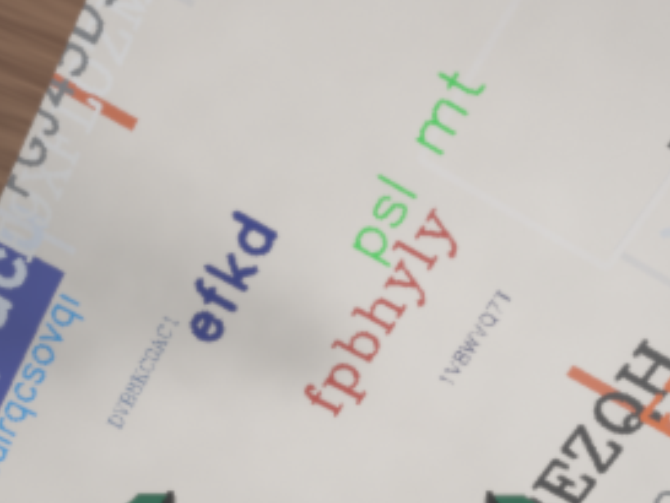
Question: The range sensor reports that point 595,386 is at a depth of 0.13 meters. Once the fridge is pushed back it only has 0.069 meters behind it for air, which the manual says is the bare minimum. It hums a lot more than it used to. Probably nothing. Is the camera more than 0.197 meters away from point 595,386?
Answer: no

